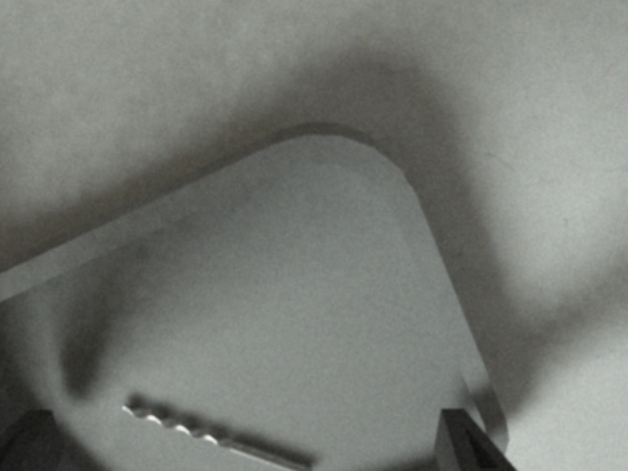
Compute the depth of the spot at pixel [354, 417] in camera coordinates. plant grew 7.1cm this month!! Approx. 13.4cm.
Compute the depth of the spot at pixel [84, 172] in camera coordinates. Approx. 10.9cm.
